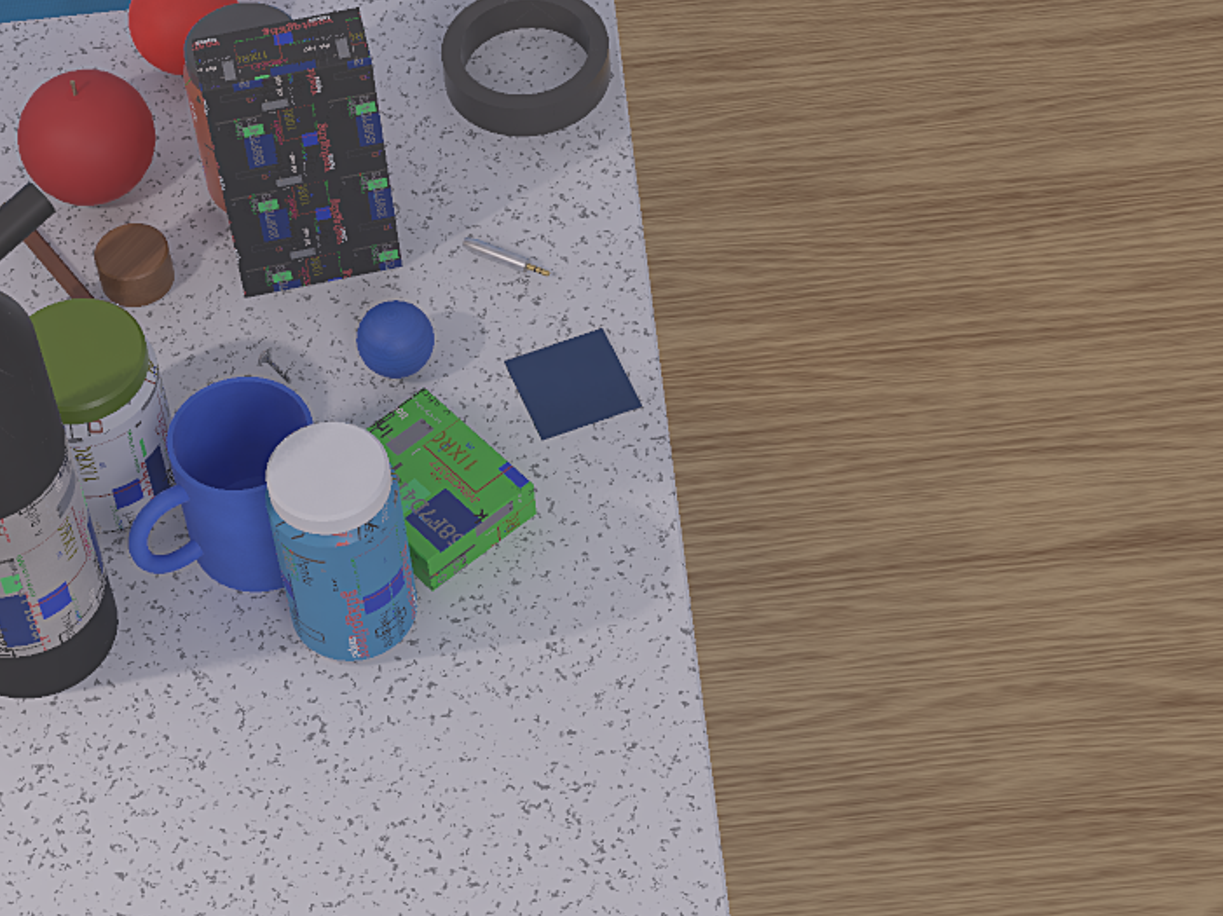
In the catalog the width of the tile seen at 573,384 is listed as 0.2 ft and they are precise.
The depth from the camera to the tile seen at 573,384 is 6.2 ft.
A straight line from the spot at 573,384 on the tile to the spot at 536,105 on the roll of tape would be 0.7 ft long.
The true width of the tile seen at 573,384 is 0.2 ft.
